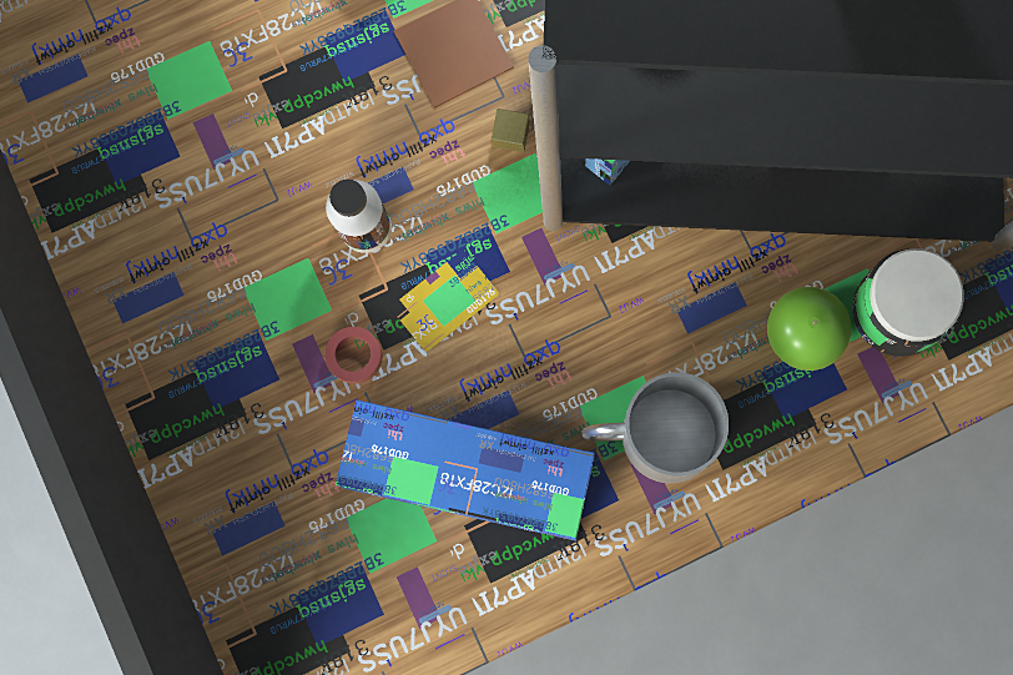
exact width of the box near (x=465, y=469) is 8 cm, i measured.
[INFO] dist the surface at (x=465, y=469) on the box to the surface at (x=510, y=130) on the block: 34 cm
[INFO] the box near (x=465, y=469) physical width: 8 cm
